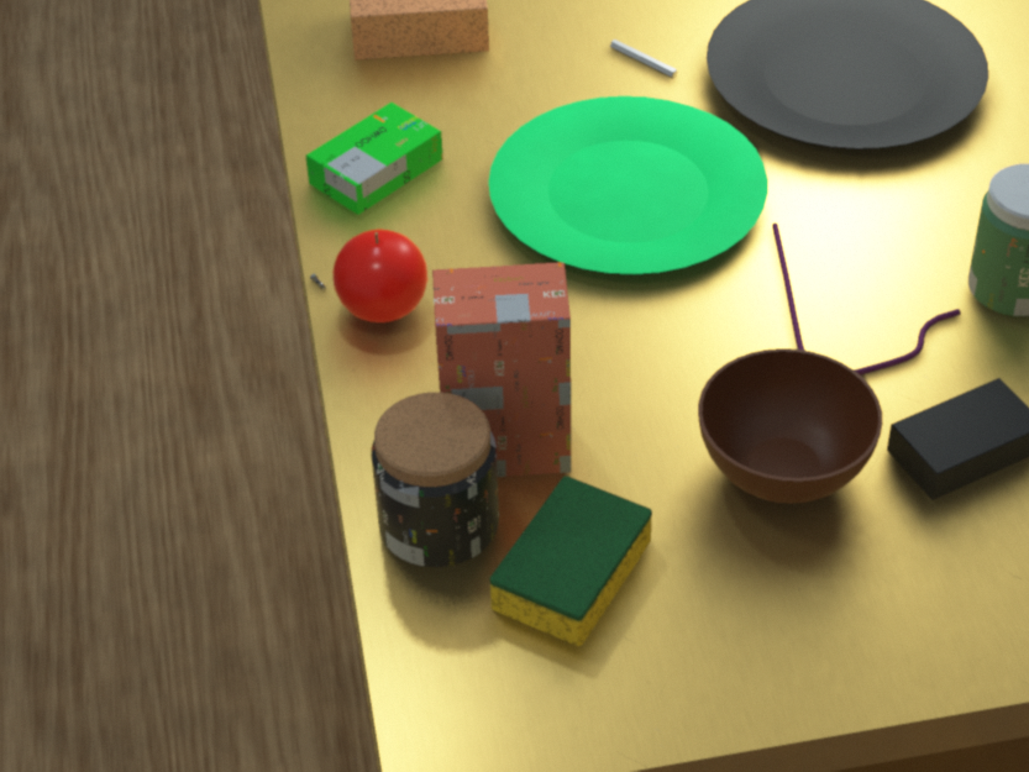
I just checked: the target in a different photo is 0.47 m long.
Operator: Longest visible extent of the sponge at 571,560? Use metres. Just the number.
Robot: 0.12
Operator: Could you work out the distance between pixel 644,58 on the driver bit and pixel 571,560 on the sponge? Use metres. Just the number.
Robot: 0.65
